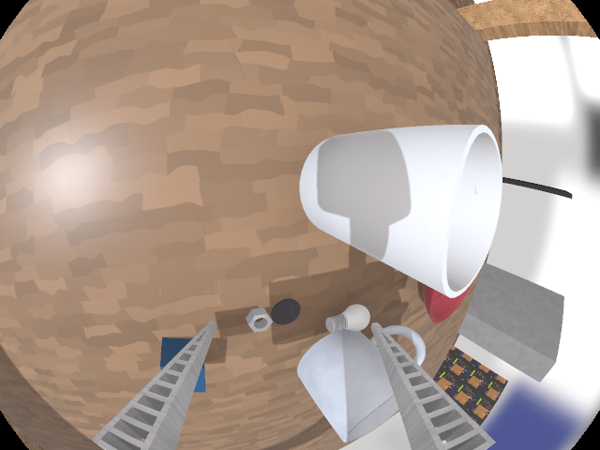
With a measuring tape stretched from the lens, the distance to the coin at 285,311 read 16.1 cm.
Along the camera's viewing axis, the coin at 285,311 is 16.1 cm out.
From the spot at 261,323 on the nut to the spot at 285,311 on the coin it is 2.1 cm.
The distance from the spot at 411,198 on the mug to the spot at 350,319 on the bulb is 13.9 cm.
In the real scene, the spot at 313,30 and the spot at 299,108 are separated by 6.8 cm, point to point.
